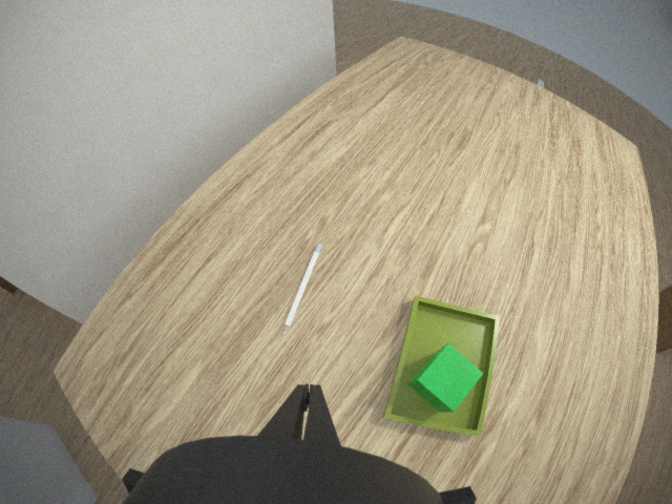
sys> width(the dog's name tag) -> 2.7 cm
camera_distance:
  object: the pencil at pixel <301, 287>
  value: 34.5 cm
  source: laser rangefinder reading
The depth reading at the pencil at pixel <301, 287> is 34.5 cm.
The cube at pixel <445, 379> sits 24.4 cm from the camera.
